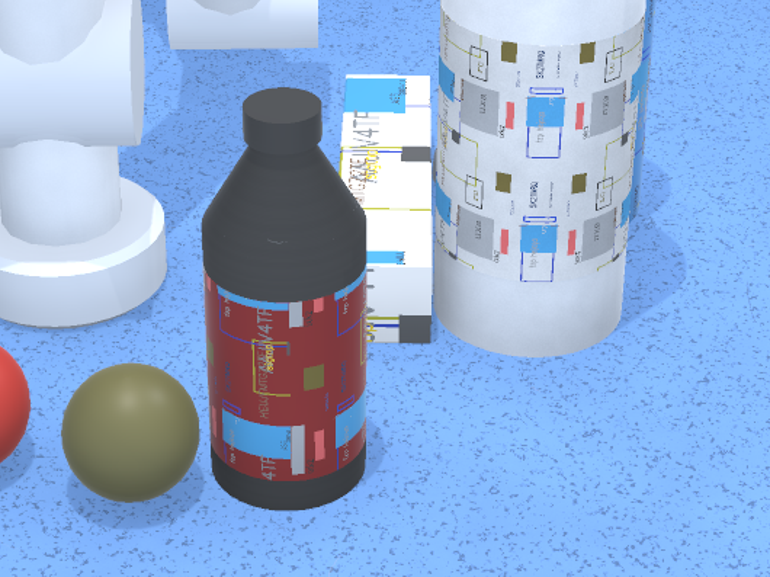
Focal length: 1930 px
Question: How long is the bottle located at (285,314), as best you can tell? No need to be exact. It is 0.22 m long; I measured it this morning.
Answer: 0.22 m

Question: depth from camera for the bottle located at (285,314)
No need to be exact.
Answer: Around 0.93 m

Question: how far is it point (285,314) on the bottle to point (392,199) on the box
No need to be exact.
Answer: Around 0.24 m

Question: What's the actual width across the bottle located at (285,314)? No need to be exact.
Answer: Around 0.08 m

